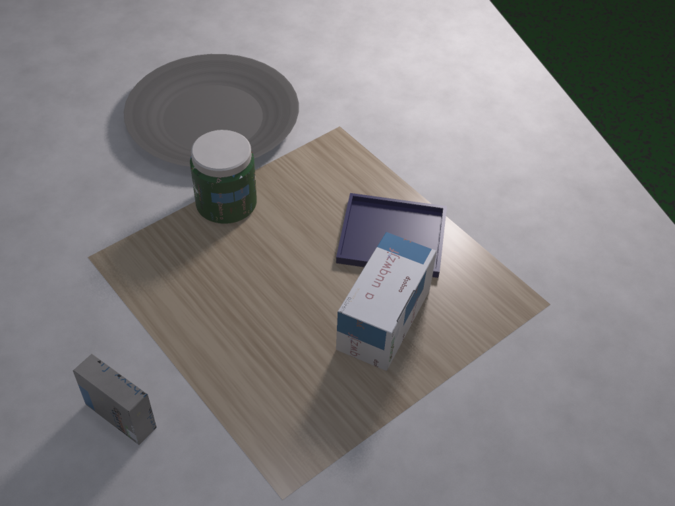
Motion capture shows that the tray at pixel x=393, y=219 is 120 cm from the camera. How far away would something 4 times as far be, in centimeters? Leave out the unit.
480
